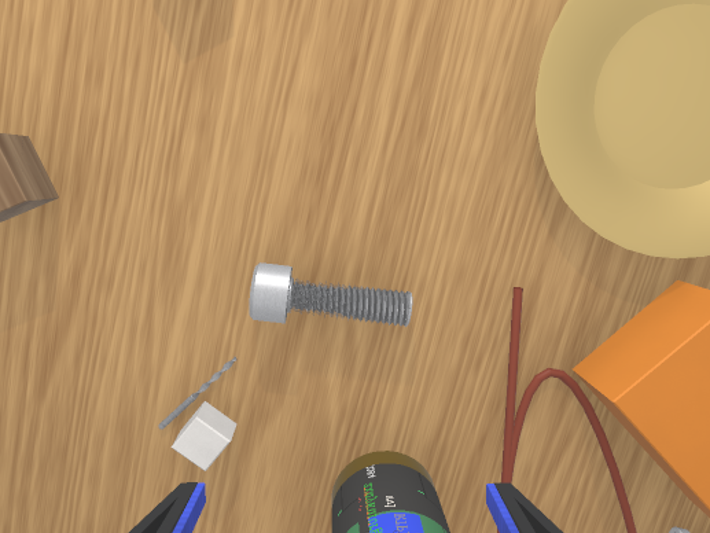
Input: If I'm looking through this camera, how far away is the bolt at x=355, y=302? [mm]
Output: 300
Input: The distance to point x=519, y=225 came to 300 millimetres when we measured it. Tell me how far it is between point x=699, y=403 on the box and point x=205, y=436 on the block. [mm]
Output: 243
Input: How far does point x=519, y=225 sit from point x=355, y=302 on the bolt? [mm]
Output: 97
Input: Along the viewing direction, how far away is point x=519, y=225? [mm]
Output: 300
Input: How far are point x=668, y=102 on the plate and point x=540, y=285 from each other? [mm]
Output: 109
